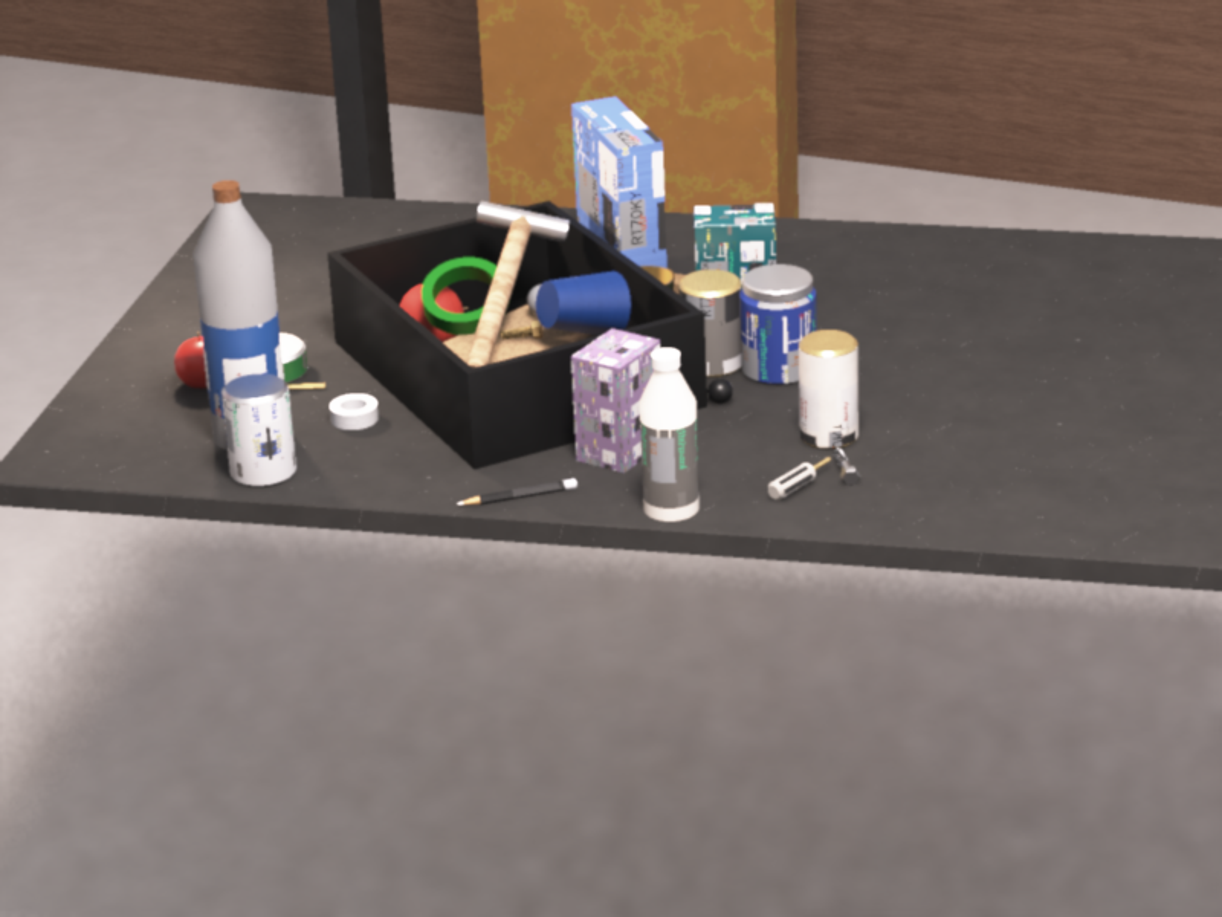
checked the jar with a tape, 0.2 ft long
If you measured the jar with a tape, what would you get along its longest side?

0.2 ft

